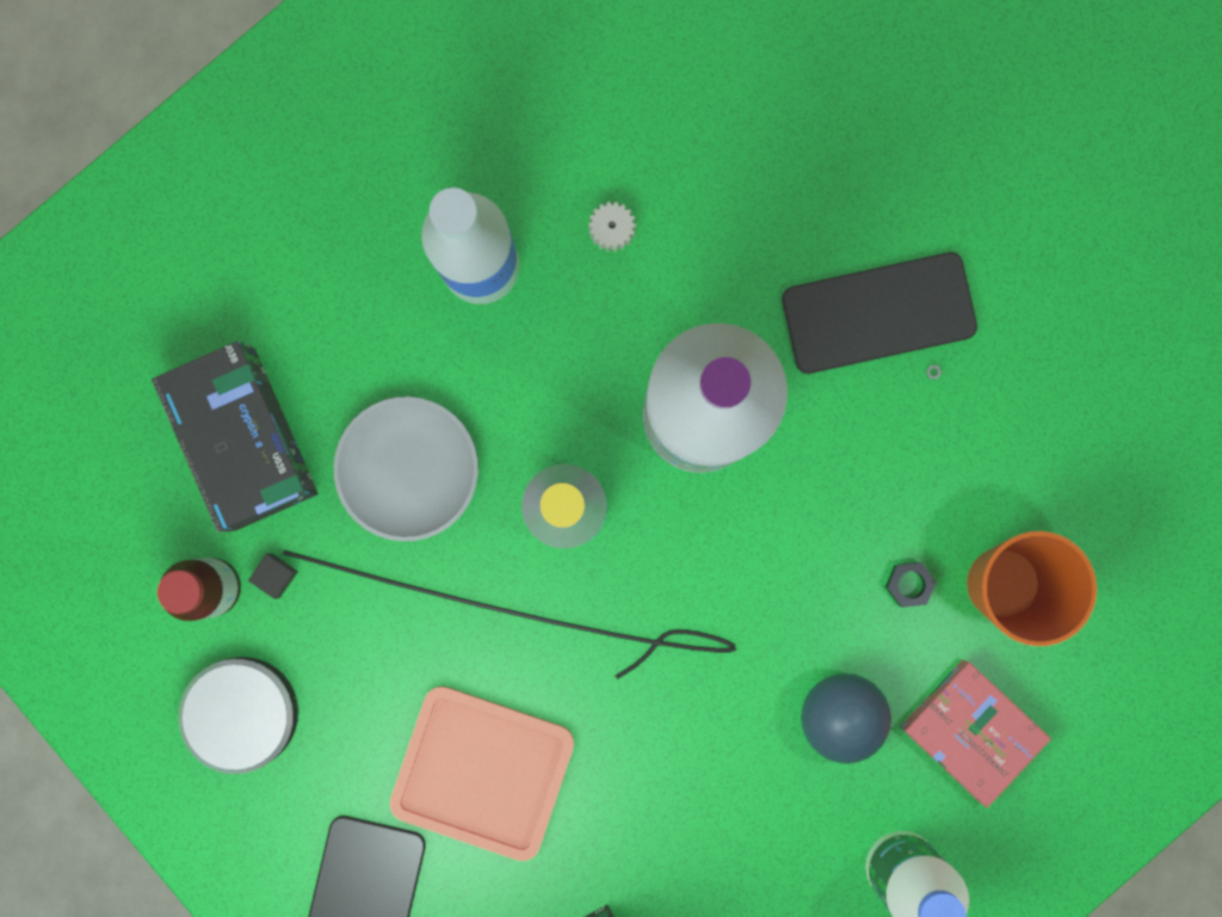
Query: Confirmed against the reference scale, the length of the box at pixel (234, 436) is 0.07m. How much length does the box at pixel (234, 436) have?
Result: 0.07m
